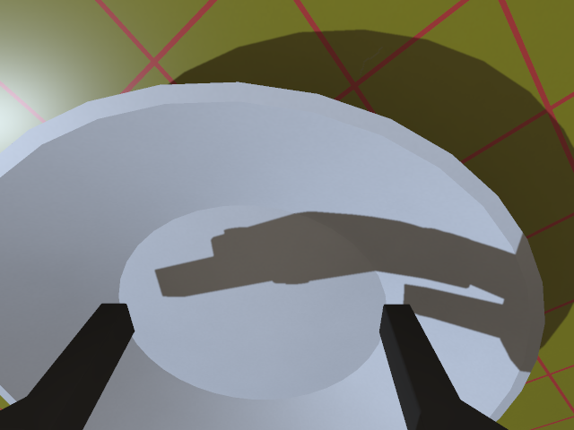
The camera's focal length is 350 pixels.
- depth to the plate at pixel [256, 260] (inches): 3.8
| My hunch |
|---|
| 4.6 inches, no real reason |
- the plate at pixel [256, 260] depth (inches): 3.8
